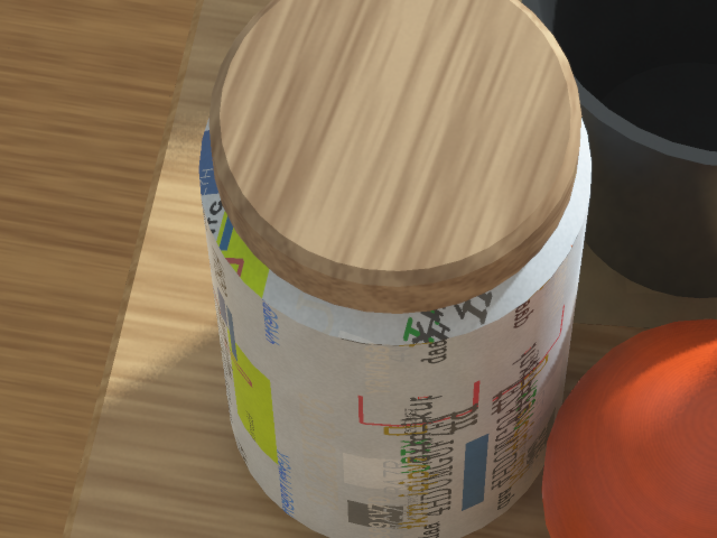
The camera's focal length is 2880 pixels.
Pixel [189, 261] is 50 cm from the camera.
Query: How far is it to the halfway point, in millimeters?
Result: 250 millimetres
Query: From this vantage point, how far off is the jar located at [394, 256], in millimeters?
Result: Approx. 386 millimetres
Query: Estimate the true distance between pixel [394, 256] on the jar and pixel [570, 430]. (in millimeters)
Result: Approx. 69 millimetres
